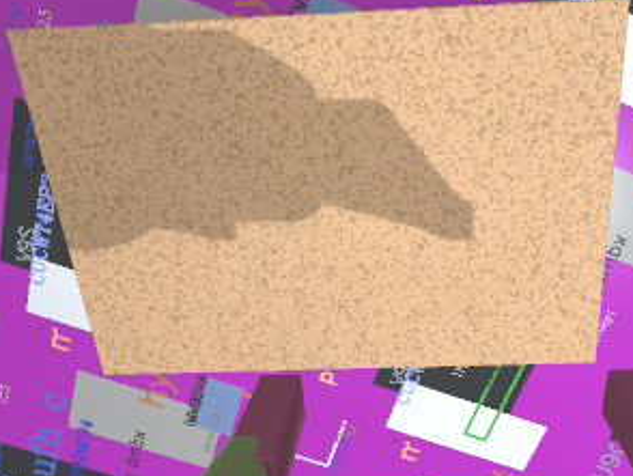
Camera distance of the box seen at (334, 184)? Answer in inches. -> The camera is 7.7 inches from the box seen at (334, 184).
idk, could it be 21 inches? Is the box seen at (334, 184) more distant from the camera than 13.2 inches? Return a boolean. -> false
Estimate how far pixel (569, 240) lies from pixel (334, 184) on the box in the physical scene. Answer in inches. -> 3.8 inches or so.
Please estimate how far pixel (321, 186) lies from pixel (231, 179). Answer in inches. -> My estimate is 1.4 inches.
